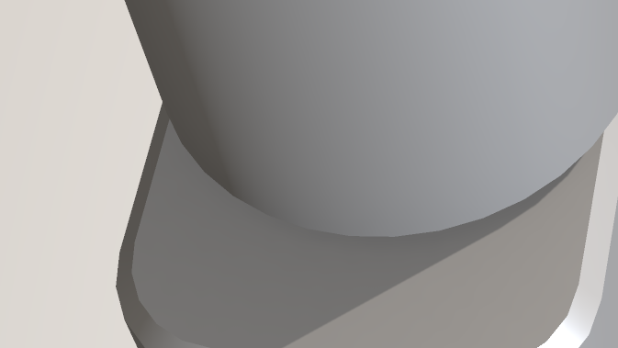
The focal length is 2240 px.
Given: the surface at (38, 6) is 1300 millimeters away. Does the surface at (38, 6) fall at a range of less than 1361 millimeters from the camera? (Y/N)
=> Y
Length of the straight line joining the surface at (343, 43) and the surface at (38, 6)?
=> 1120 millimeters
